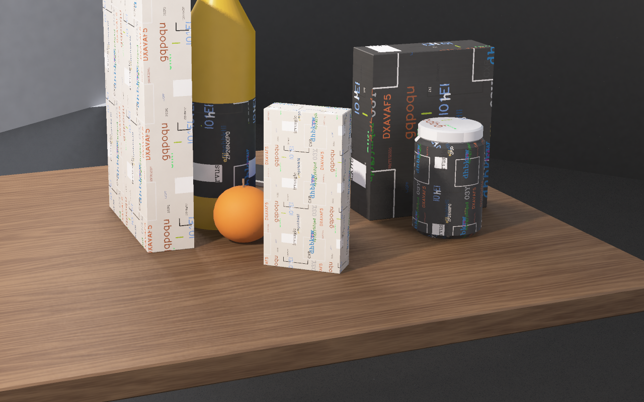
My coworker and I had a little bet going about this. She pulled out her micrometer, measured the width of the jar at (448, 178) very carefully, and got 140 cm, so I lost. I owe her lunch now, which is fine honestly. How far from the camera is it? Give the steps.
140 cm can't be right, so I'll go by the picture.
Actual size ≈ 8.2 cm
Opposite edges: (413, 176), (483, 179)
Size in pixels = √((483 − 413)² + (179 − 176)²) = 70 px
Focal length ≈ 1350 px
Distance from the camera = focal length × actual size ÷ size in pixels = 1350 × 8.2 ÷ 70 = 158.1 cm
